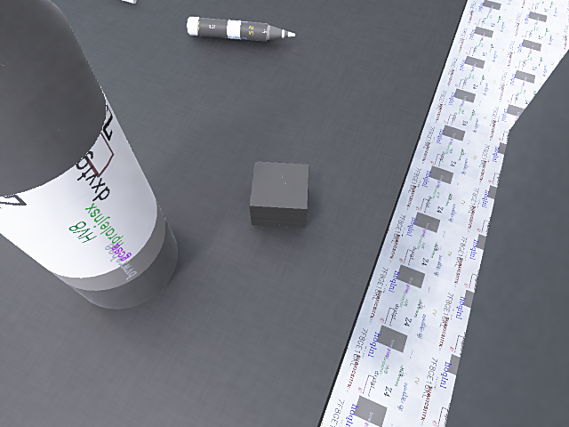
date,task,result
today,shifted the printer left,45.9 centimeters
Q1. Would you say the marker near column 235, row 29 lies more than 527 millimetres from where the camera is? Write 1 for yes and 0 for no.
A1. 0

